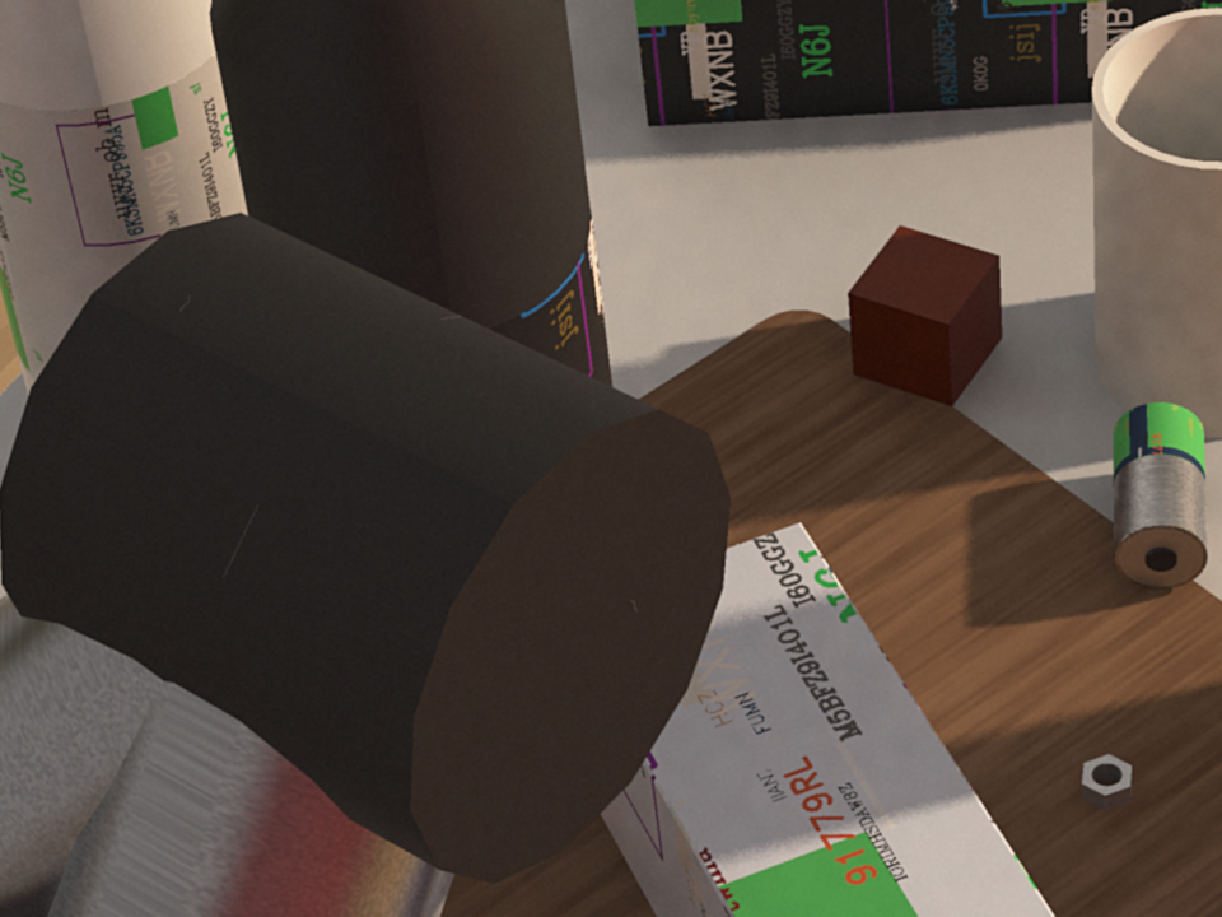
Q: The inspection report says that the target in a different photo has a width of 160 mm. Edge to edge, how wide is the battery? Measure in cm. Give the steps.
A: Depth ≈ 117.1 cm
Opposite edges: (1114, 496), (1205, 495)
Span in the image = √((1205 - 1114)² + (496 - 495)²) = 91 px
Focal length ≈ 4160 px
True span = depth · span in the image / focal length = 117.1 · 91 / 4160 = 2.6 cm
